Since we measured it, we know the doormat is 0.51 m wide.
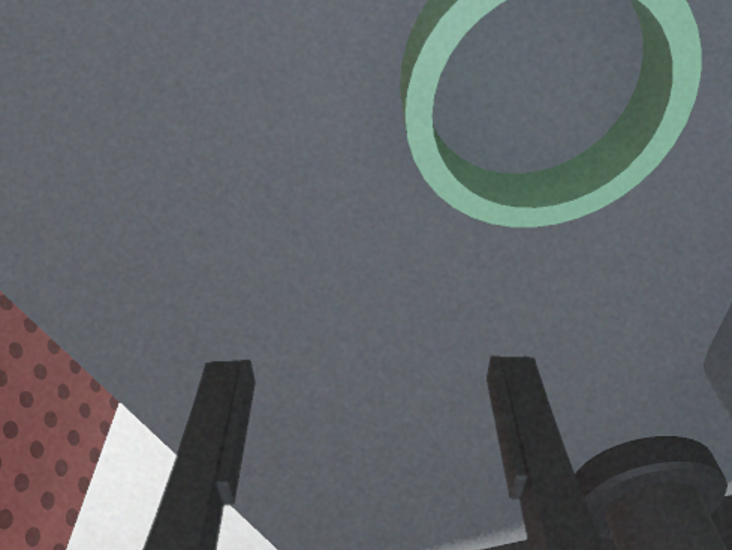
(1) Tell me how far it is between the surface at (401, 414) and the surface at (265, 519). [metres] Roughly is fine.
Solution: 0.14
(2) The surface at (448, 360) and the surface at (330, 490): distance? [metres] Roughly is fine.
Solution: 0.13
